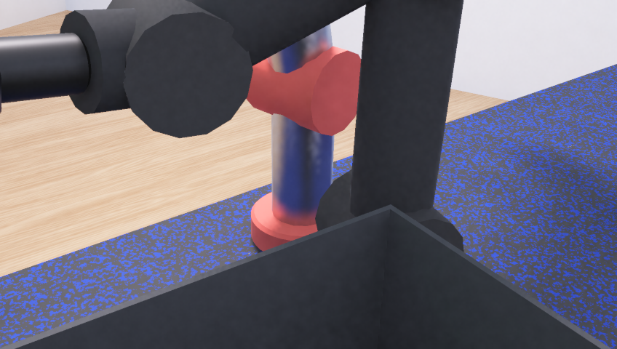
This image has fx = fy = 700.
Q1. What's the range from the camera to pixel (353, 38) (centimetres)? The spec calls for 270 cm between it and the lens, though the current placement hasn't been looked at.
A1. 323.6 centimetres

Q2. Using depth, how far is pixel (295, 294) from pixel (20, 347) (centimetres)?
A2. 16.7 centimetres

